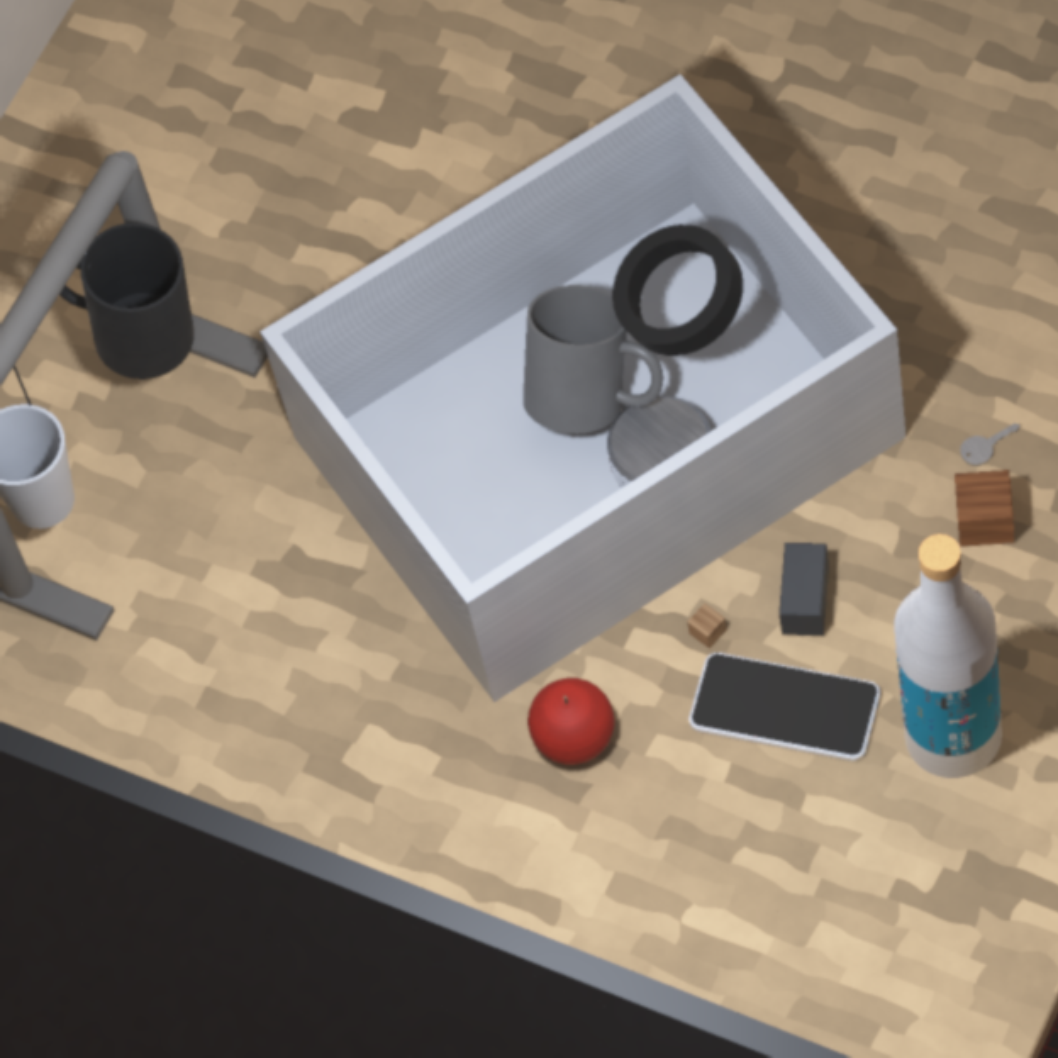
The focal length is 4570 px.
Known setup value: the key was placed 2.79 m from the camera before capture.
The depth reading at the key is 2.79 m.
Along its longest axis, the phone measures 0.11 m.
